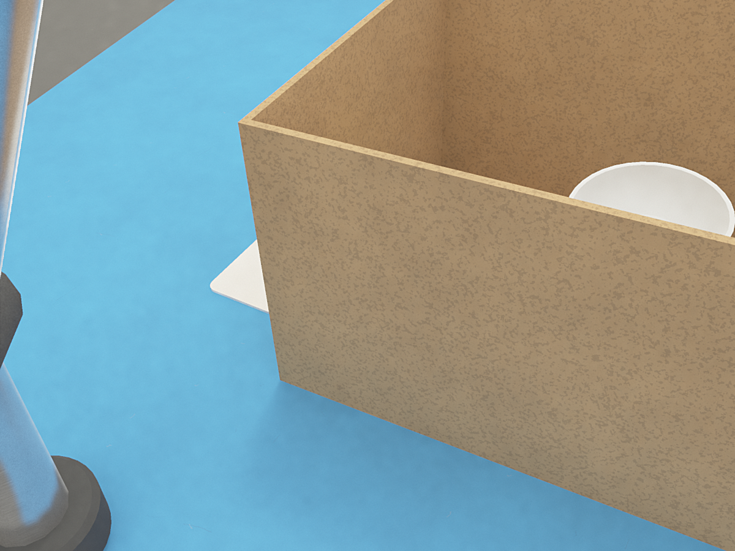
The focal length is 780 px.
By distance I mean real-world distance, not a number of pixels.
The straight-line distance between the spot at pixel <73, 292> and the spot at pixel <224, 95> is 14 in.
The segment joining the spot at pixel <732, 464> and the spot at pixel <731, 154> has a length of 11.8 in.
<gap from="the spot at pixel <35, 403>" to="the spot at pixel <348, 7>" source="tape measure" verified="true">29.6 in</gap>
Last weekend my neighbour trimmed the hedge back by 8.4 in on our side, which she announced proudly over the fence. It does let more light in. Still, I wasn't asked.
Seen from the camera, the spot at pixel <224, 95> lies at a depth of 36.7 in.
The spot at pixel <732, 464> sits 16.9 in from the camera.
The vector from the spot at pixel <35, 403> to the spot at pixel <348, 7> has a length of 29.6 in.
